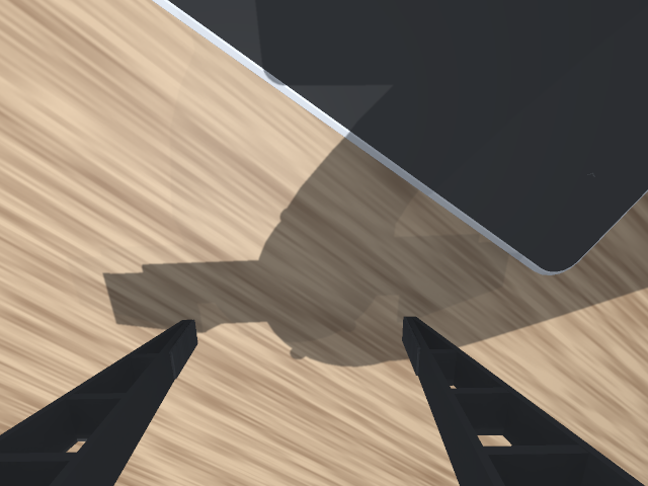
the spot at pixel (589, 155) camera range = 3.8 inches
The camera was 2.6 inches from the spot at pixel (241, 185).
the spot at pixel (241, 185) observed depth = 2.6 inches
